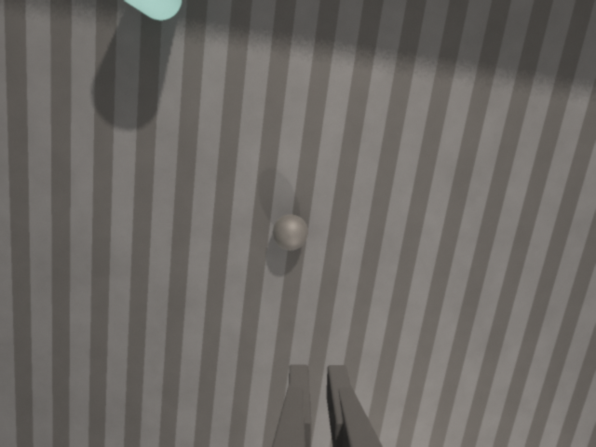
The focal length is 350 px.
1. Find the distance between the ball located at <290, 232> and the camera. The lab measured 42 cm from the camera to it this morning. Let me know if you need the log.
42 cm
